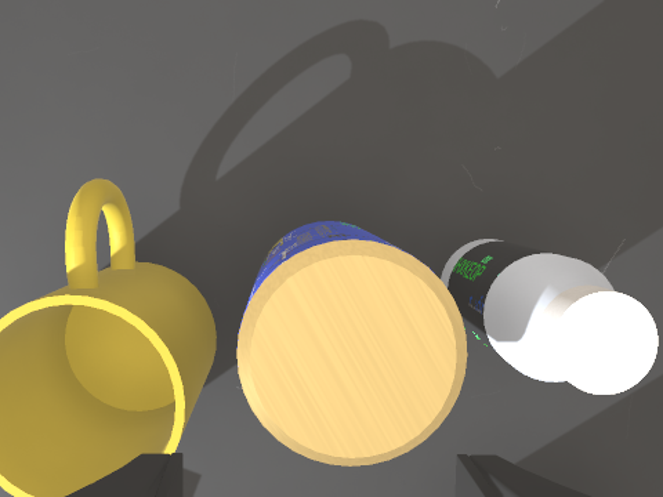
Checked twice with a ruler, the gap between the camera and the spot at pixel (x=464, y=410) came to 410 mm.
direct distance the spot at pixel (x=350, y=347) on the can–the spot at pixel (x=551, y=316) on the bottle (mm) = 76
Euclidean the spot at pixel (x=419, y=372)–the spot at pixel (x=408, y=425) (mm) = 20
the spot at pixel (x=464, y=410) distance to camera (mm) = 410
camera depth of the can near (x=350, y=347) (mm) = 247
